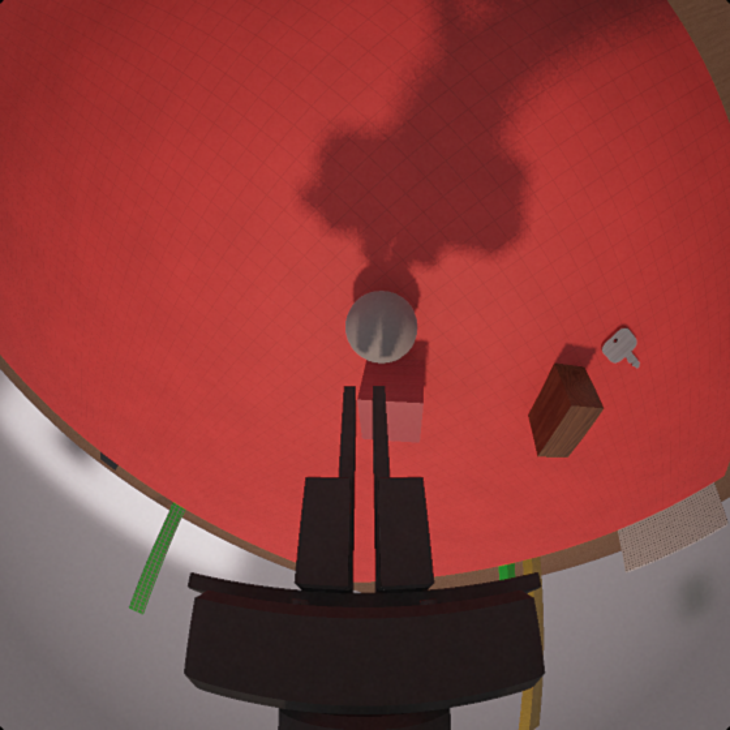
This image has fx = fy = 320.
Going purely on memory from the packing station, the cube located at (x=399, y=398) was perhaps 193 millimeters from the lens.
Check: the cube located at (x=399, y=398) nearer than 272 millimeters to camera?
Yes.

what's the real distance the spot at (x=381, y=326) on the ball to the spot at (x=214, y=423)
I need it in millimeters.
About 237 millimeters.

